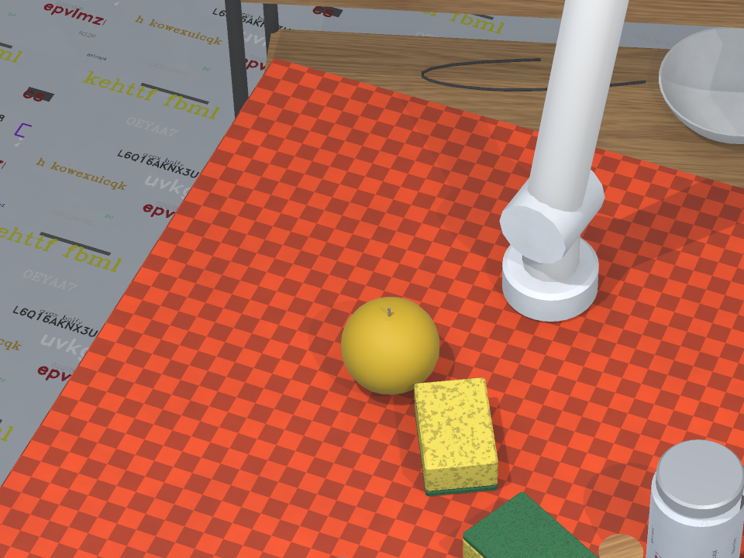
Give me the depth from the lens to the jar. Around 2.12 meters
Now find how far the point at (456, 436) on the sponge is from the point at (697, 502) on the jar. Around 0.25 meters
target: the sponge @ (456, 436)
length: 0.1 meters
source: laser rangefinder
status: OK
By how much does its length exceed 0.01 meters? 0.09 meters
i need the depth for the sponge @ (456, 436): Around 2.39 meters
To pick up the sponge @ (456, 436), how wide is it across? Around 0.06 meters
